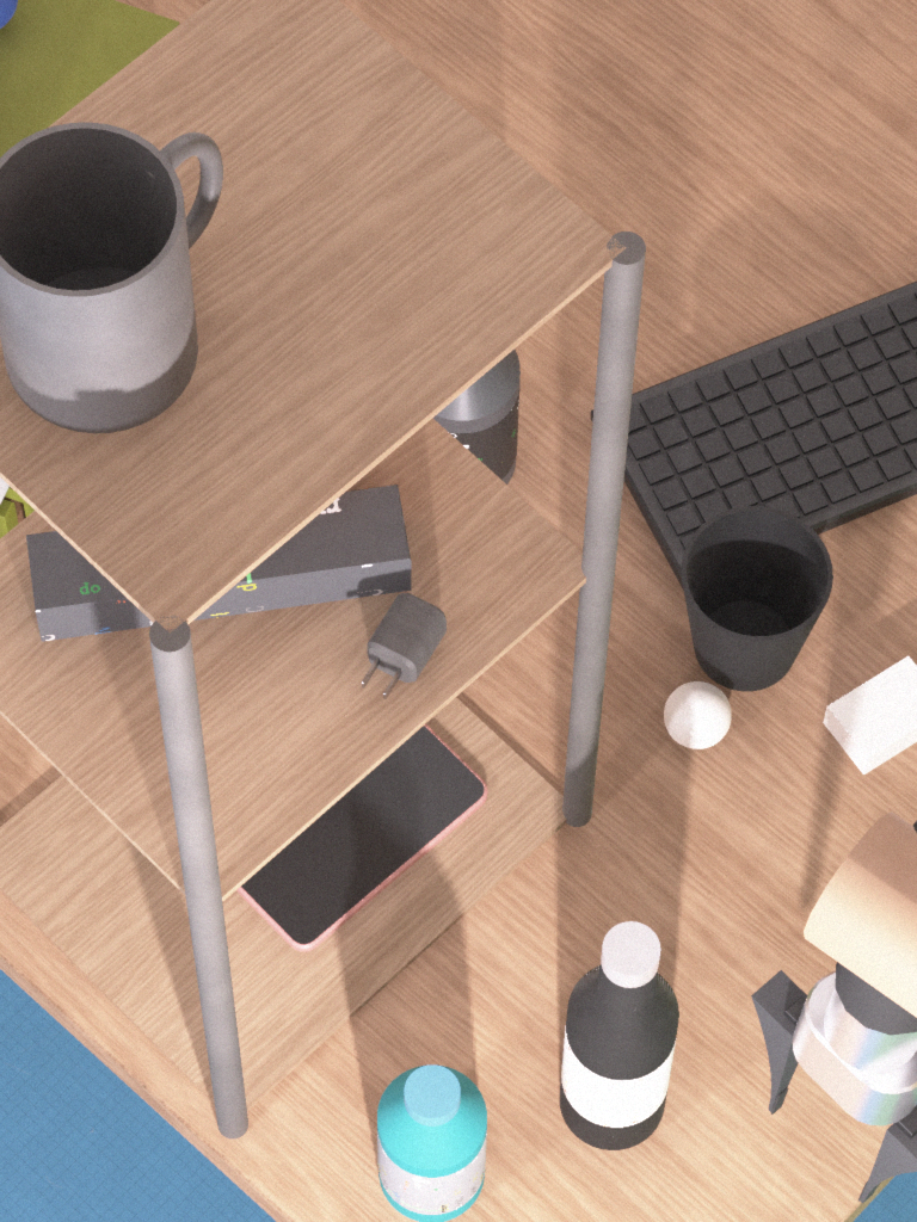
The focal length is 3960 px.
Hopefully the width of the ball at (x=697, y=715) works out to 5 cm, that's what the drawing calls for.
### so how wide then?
The ball at (x=697, y=715): about 4 cm.

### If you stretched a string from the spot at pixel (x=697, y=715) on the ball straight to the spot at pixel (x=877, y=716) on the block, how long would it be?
~11 cm

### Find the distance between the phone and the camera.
229 cm or so.

